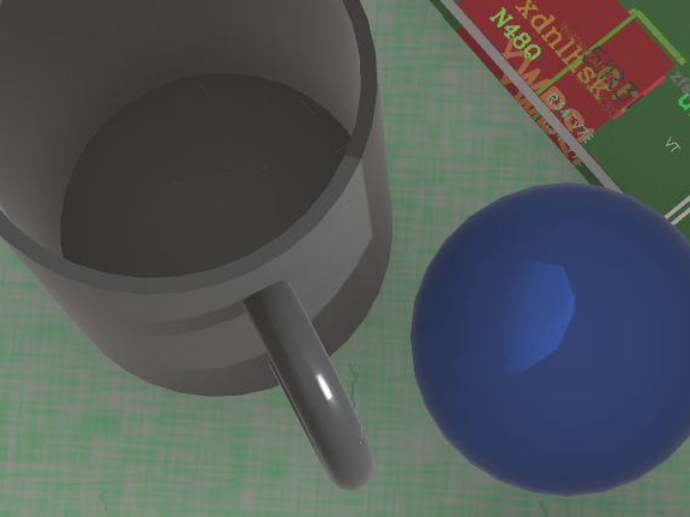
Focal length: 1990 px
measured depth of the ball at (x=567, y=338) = 39 cm.
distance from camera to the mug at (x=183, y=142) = 46.9 cm.
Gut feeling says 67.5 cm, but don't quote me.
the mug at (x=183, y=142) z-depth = 46.9 cm.
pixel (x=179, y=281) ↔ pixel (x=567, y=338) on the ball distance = 8.1 cm.
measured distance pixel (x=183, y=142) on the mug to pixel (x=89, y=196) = 2.5 cm.
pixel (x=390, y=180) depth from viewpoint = 46.9 cm.
